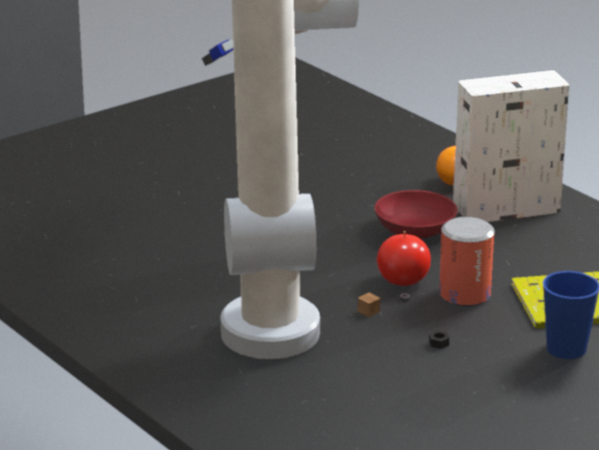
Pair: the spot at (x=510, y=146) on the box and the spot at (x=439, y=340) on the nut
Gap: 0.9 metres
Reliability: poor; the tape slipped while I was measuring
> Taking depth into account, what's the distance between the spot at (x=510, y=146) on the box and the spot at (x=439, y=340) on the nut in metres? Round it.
0.4
